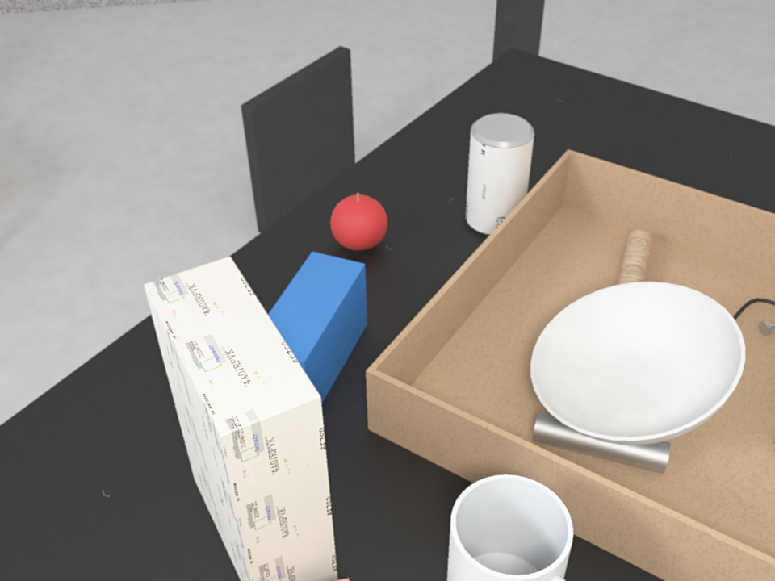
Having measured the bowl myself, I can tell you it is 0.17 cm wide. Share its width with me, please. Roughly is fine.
I think there's been a mix-up: it looks like 0.17 m, not 0.17 cm.

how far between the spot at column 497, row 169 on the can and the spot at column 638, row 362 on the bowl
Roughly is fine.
That's roughly 0.26 m.

